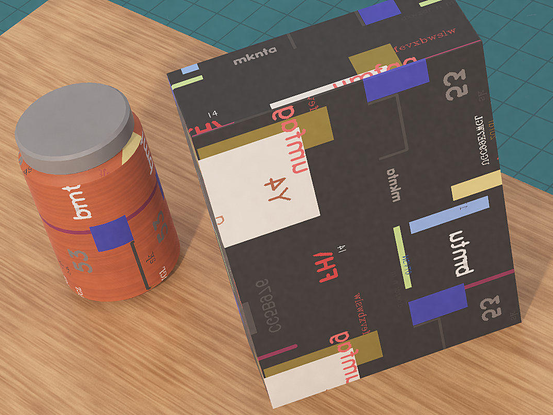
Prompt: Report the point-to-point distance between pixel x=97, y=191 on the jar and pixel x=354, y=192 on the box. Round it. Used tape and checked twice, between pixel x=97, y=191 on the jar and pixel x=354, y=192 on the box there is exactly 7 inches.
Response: I'll go with the given 7 inches.

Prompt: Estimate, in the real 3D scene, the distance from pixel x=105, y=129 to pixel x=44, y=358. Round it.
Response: Straight line: 6 inches.

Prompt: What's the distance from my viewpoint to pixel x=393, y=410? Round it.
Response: Depth: 36 inches.

